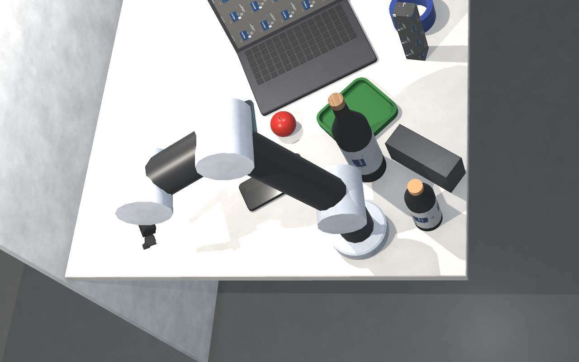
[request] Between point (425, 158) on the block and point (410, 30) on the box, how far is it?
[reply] 0.29m
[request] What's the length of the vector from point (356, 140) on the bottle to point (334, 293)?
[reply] 1.12m
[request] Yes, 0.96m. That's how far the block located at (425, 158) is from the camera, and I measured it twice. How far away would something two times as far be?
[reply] 1.92m
